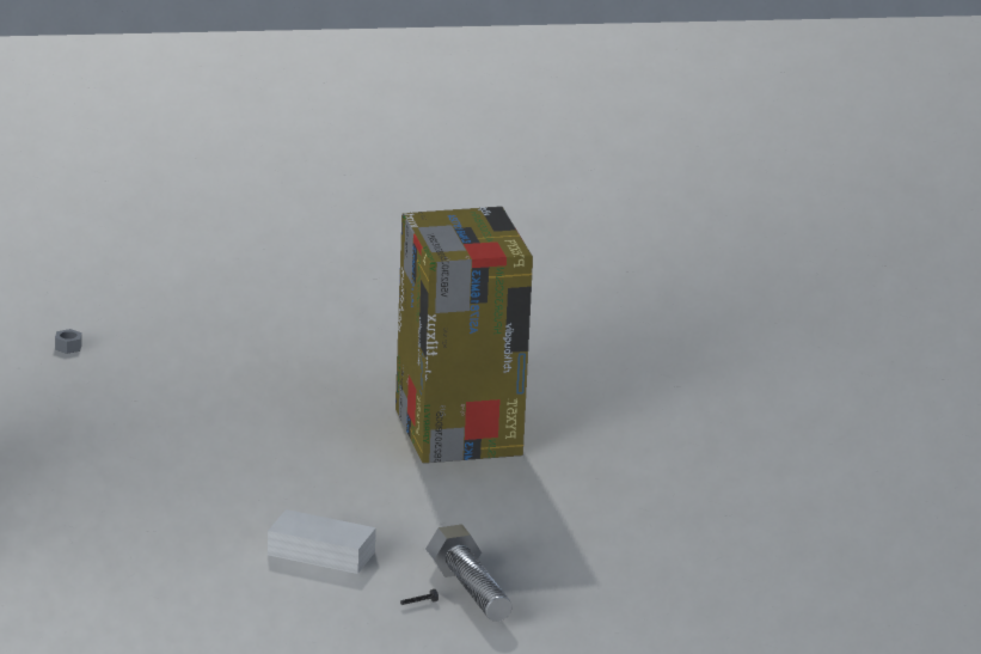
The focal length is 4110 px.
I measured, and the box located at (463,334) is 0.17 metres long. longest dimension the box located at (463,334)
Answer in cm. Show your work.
Real size ≈ 17.0 cm (your figure)
So the length is 17.0 cm.
